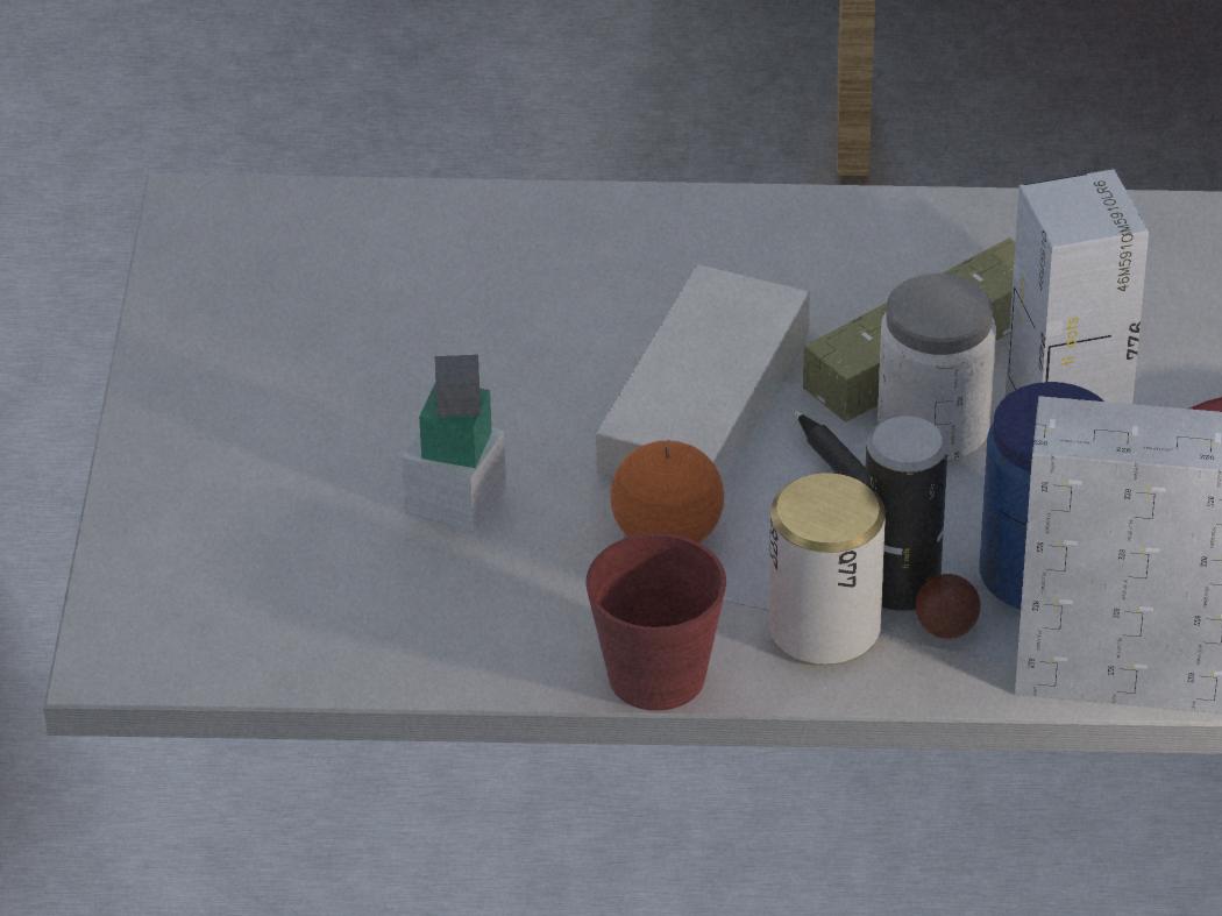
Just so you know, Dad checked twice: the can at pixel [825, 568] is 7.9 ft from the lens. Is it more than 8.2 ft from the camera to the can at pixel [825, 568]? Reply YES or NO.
NO
